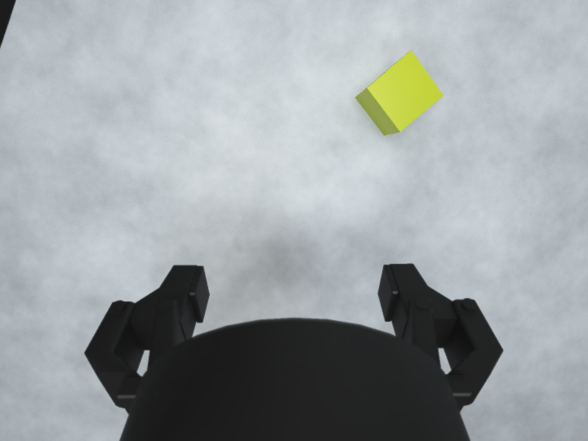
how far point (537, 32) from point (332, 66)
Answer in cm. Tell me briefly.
roughly 20 centimeters
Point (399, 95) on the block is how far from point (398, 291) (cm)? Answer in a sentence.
The distance is about 22.2 centimeters.
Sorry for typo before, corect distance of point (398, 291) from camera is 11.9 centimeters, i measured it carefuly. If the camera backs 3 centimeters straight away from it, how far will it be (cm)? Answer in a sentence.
It works out to 14.9 centimeters.
